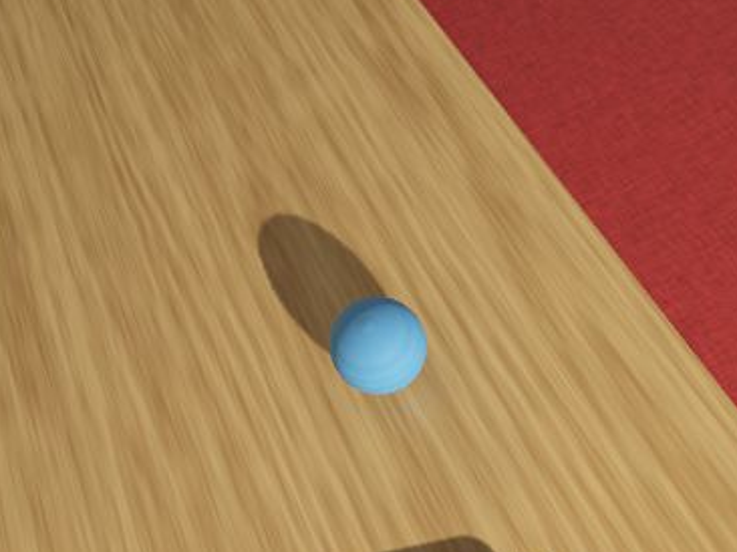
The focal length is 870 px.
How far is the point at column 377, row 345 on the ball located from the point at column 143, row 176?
About 18.7 cm
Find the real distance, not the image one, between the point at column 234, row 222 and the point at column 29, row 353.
About 12.1 cm
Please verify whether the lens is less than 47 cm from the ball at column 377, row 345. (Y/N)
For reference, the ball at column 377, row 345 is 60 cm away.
N
